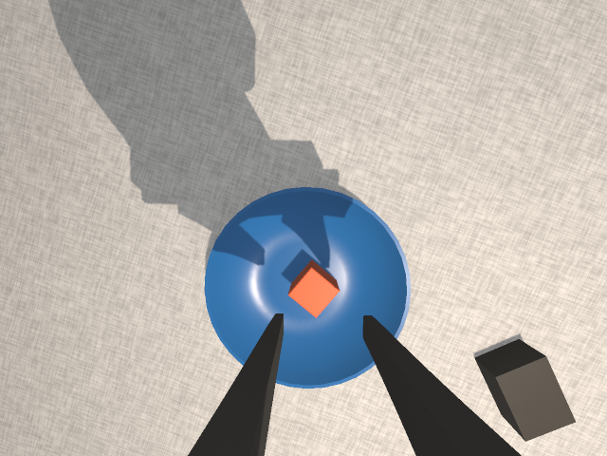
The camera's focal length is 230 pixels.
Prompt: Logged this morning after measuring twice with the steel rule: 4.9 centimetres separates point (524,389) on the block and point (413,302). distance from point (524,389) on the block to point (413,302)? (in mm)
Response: Straight line: 49 mm.

